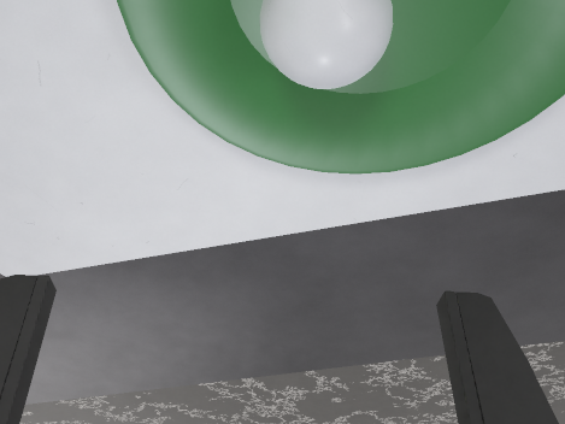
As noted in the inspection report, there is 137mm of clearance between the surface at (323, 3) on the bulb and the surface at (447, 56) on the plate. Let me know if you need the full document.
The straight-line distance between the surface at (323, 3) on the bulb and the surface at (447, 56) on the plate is 137mm.
